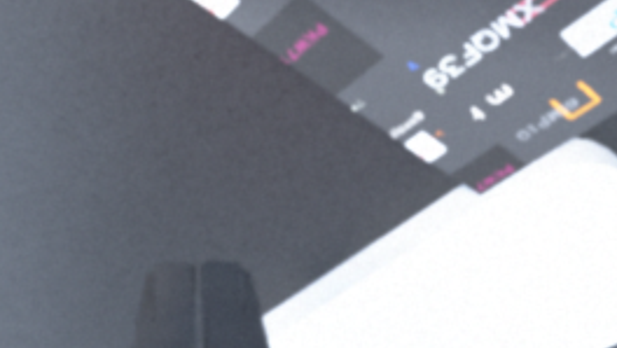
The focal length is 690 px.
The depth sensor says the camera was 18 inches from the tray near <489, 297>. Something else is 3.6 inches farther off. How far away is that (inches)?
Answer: 21.6 inches
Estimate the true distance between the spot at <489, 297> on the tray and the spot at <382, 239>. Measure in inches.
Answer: 3.7 inches
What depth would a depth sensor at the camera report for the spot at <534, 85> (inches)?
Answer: 12.5 inches
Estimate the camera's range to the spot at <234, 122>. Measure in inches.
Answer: 12.8 inches
